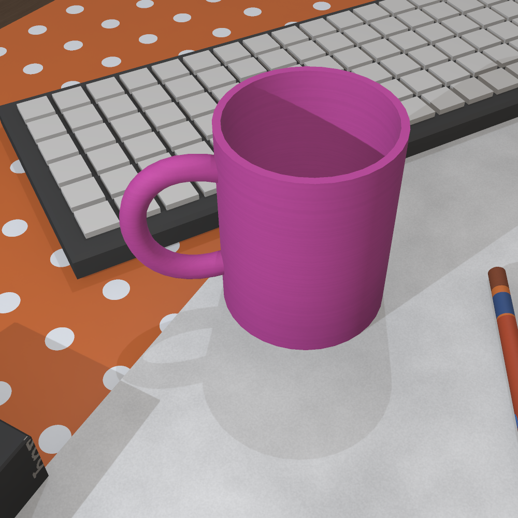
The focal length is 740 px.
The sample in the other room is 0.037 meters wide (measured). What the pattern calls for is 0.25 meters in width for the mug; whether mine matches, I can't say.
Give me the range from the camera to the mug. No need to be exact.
Its depth is about 0.25 meters.
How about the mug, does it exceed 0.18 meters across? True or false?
False
